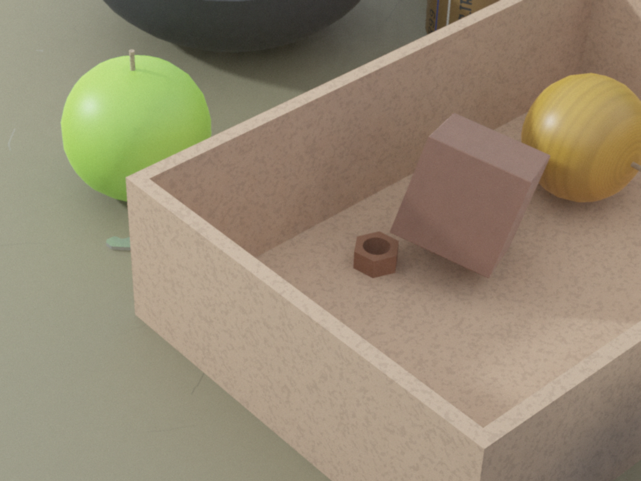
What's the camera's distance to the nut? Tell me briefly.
Roughly 66.7 cm from the viewpoint.
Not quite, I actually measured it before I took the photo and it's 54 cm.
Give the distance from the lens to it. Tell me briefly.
The depth is 54 cm.
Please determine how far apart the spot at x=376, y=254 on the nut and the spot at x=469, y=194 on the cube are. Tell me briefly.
Straight line: 4.5 cm.
